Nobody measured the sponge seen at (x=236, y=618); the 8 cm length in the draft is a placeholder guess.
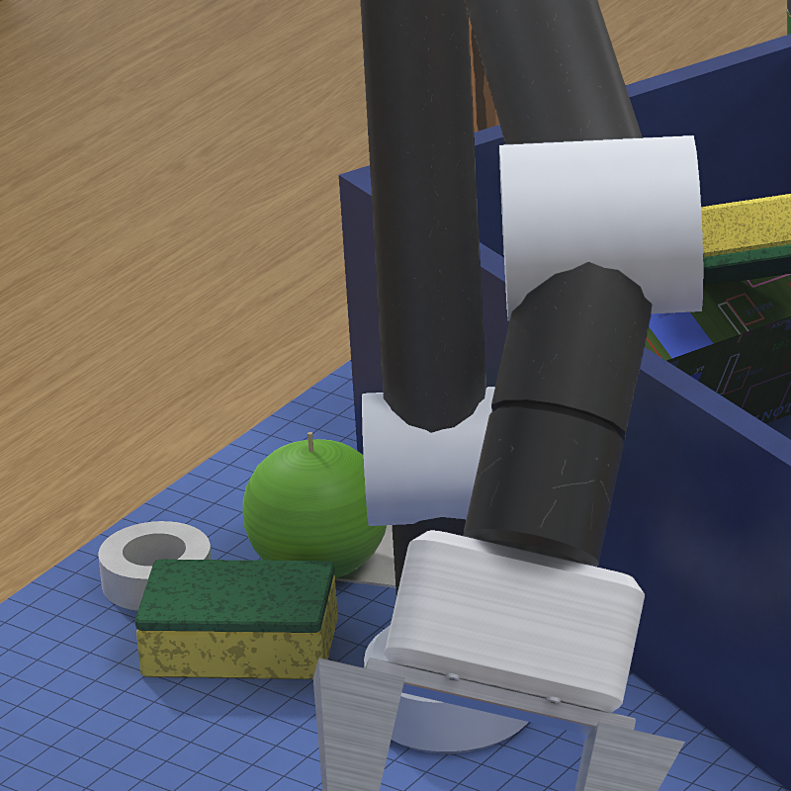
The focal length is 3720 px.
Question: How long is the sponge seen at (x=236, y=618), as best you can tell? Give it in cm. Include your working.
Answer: Distance ≈ 179.1 cm
Edge pixels: (135, 618), (336, 620)
Apparent size = √((336 − 135)² + (620 − 618)²) = 201 px
True size = distance × apparent size ÷ focal length = 179.1 × 201 ÷ 3720 = 9.7 cm
